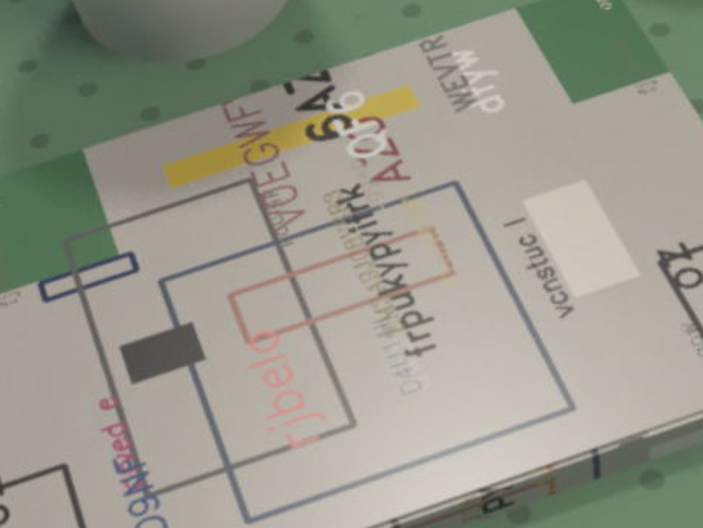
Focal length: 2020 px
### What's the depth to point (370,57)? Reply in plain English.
I'd estimate 48.2 cm.

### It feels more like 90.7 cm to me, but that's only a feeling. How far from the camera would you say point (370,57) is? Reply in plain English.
Close to 48.2 cm.

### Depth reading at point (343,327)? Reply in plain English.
Approximately 42.8 cm.

